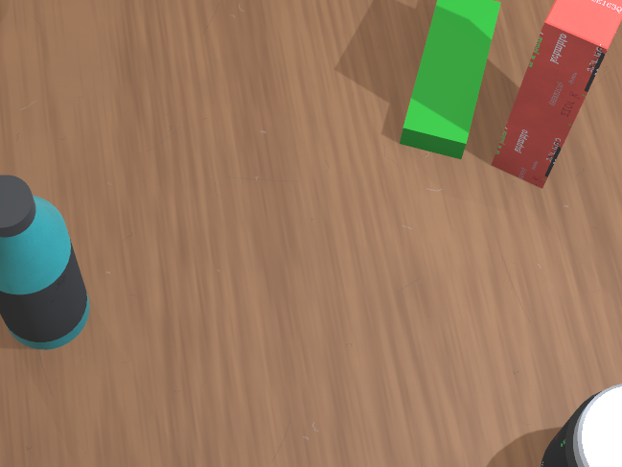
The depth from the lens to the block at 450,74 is 0.911 m.
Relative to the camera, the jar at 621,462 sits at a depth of 0.739 m.
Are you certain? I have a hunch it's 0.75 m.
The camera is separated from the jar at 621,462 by 0.739 m.
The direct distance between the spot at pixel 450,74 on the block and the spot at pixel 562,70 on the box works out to 0.143 m.
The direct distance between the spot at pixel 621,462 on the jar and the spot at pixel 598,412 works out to 0.029 m.
